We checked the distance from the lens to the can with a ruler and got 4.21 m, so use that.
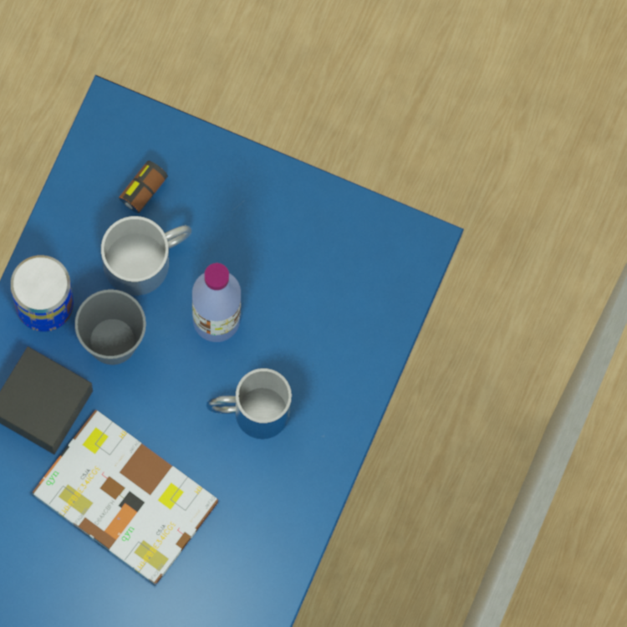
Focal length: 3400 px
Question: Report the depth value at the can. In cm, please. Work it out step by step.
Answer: Depth ~ 421.0 cm (from the question)
Answer: 421.0 cm
